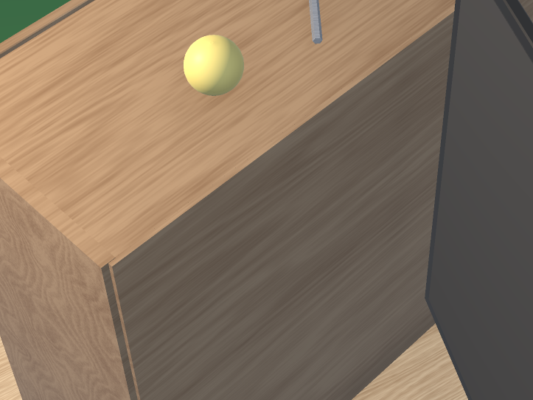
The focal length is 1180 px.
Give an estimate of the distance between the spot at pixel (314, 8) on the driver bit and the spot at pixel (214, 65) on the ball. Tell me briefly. Approximately 11.1 cm.
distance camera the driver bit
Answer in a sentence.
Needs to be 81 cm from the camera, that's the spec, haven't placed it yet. Its depth is about 82.4 cm.
